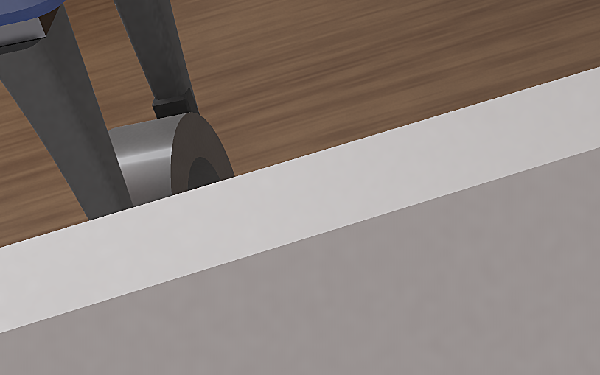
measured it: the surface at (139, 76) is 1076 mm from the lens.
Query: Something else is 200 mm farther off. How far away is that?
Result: 1276 mm
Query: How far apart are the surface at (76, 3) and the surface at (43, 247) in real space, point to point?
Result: 542 mm
